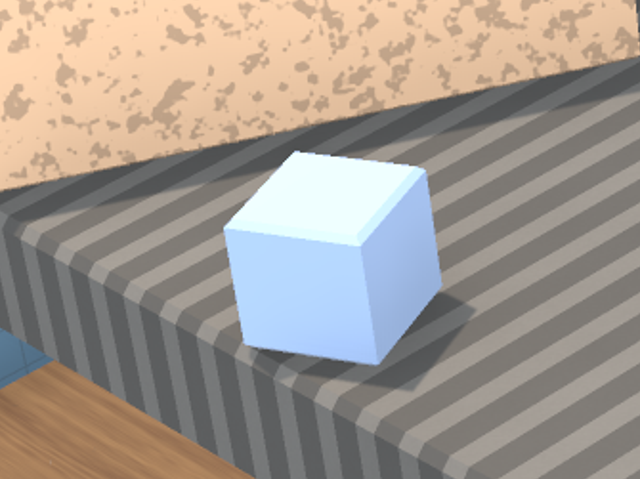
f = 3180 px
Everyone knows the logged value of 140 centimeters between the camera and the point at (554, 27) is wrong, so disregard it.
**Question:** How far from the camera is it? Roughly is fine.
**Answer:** 62 centimeters

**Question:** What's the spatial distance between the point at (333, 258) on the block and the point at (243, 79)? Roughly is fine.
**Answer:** 9 centimeters

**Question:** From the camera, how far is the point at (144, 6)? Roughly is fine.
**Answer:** 60 centimeters

